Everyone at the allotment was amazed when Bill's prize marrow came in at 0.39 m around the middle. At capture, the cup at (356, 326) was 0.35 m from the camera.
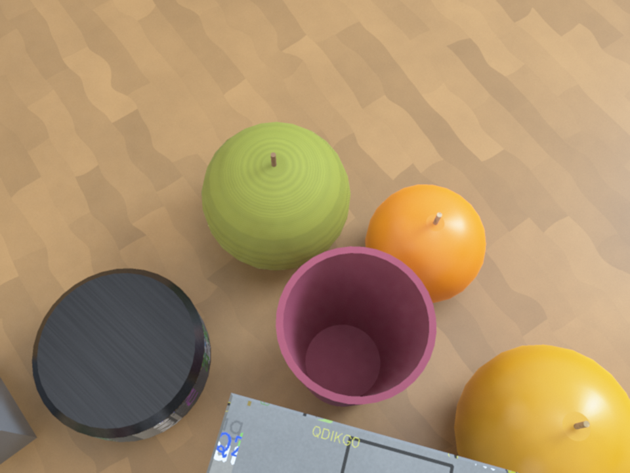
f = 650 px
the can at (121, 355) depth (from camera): 0.31 m
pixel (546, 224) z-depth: 0.38 m
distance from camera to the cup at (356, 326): 0.35 m
